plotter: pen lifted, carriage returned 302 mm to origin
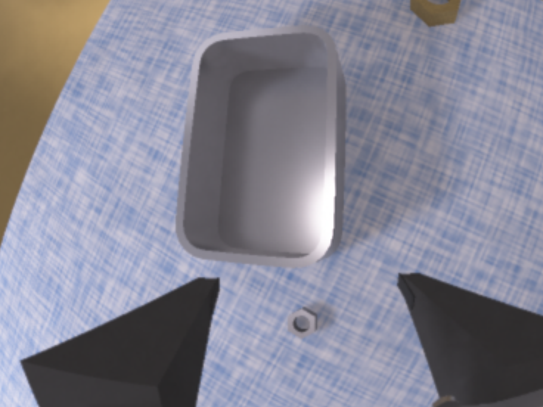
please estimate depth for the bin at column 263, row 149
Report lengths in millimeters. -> 294 mm
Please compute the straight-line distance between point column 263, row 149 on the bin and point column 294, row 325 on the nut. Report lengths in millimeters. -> 132 mm
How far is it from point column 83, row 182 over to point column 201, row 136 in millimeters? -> 157 mm
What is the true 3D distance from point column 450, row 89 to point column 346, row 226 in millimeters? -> 128 mm
